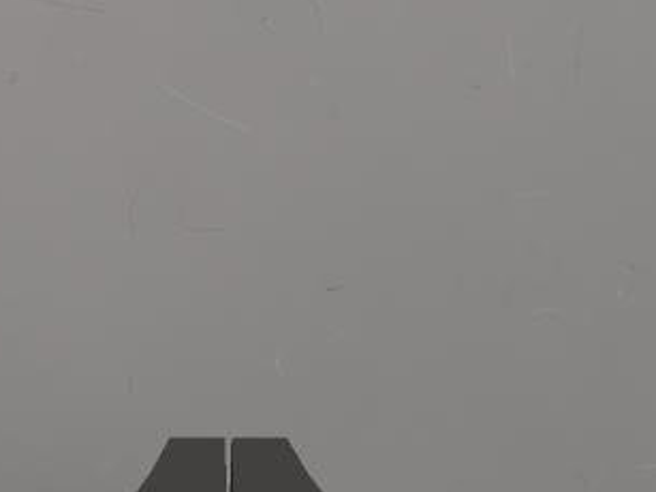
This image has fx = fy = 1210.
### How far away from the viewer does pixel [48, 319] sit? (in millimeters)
That's 194mm.

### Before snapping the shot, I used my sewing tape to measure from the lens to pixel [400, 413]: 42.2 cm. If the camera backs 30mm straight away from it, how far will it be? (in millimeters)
Going by the figure you gave, it's 452mm.

